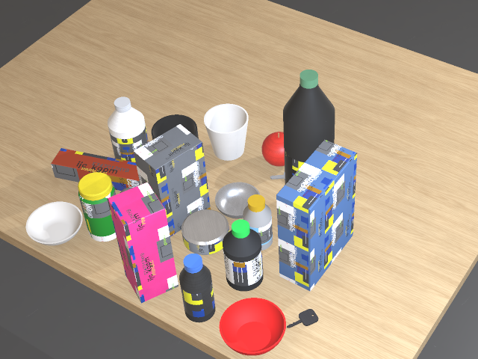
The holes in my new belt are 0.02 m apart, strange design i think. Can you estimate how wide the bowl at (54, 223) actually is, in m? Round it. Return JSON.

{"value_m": 0.1}

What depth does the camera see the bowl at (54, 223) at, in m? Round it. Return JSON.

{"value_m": 1.6}

